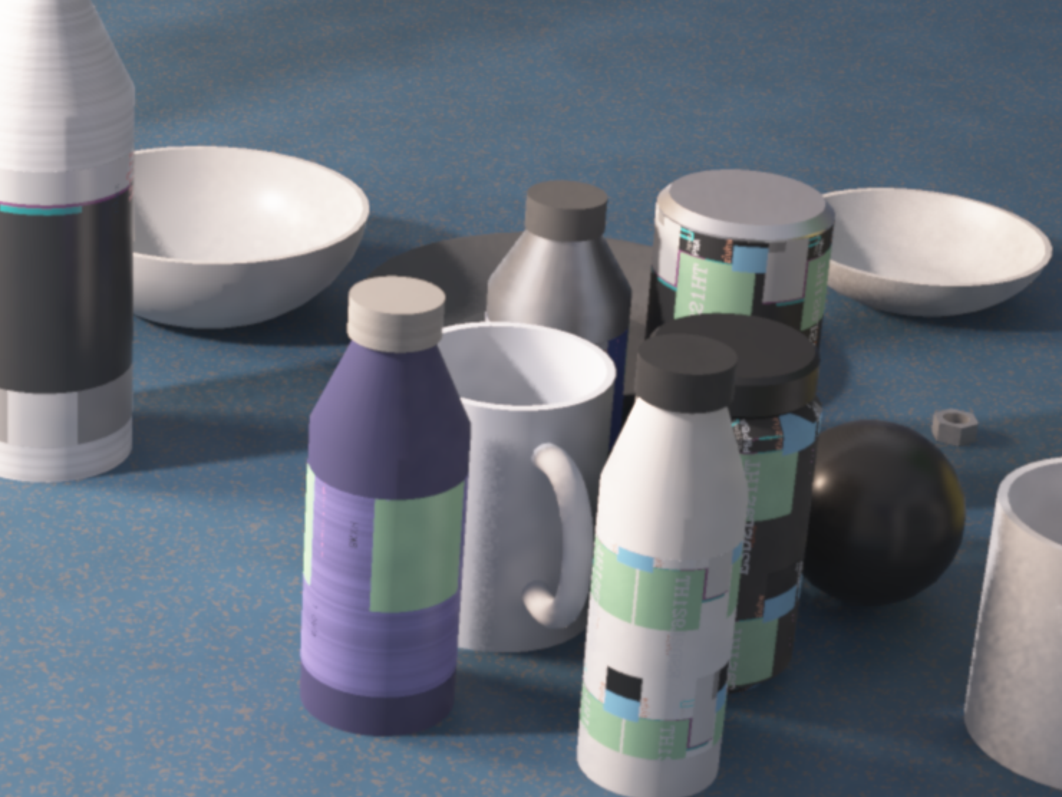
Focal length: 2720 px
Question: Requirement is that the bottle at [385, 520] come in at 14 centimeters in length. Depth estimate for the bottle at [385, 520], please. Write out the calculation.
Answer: Actual span ≈ 15.2 cm
Edge pixels: (373, 736), (399, 277)
Span in pixels = sqrt((399 - 373)^2 + (736 - 277)^2) = 460 px
Depth = focal length * actual span / span in pixels = 2720 * 15.2 / 460 = 89.9 cm
